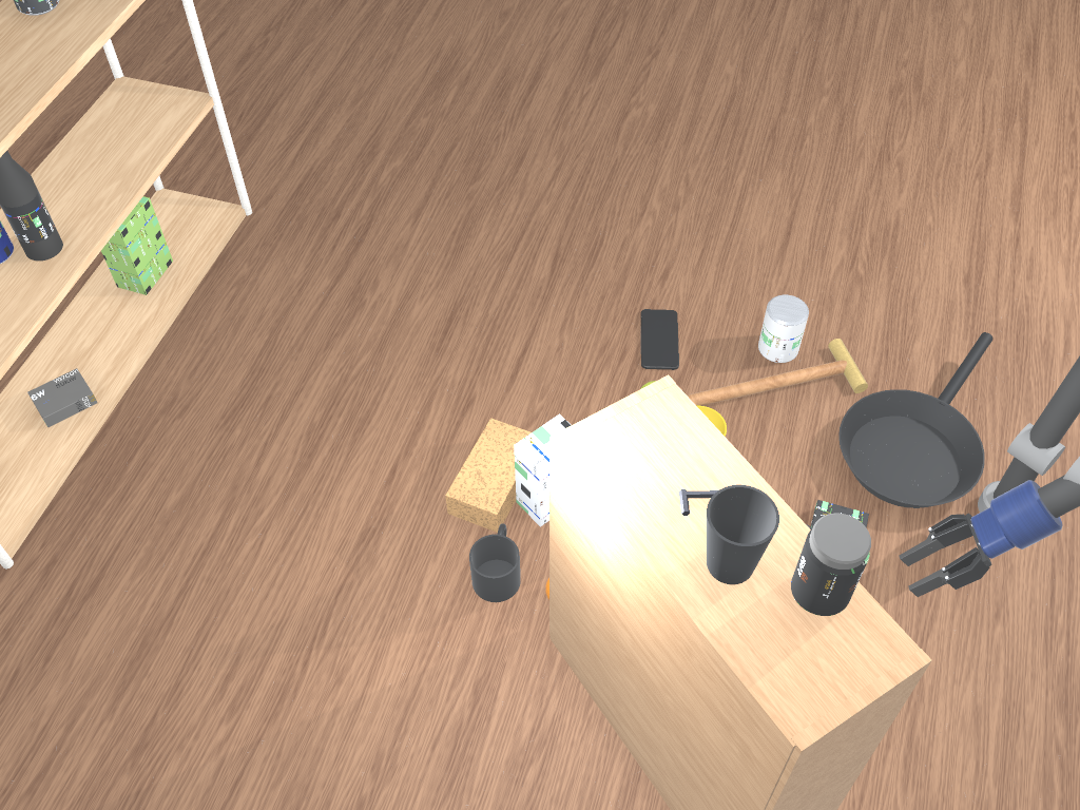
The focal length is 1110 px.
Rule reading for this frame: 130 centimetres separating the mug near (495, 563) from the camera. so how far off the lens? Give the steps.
Distance ≈ 130.0 cm (given)
No estimate is needed, so the answer is 130.0 cm.
